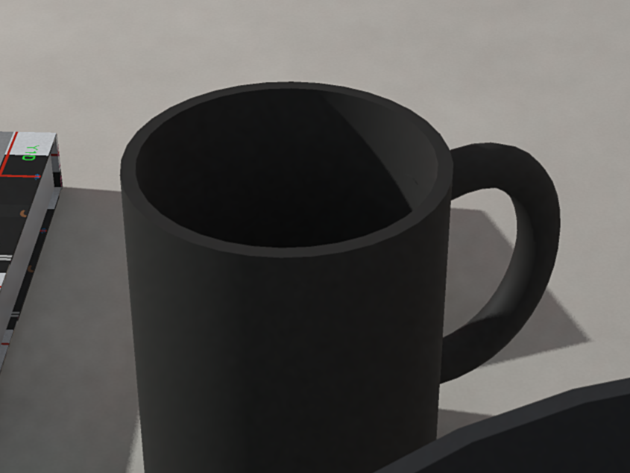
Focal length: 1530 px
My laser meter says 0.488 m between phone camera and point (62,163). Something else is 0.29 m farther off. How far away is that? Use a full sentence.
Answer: It works out to 0.778 m.
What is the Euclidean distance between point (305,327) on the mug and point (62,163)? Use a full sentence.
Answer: Between point (305,327) on the mug and point (62,163), the distance is 0.21 m.
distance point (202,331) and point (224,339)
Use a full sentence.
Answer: The vector from point (202,331) to point (224,339) has a length of 0.005 m.
